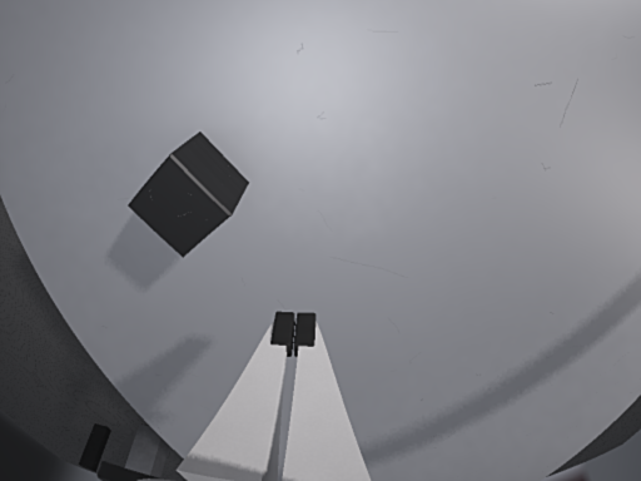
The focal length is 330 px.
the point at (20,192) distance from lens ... 14 cm
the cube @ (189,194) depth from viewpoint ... 11 cm
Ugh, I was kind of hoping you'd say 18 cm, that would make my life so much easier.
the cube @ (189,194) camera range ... 11 cm
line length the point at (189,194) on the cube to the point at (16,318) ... 204 cm
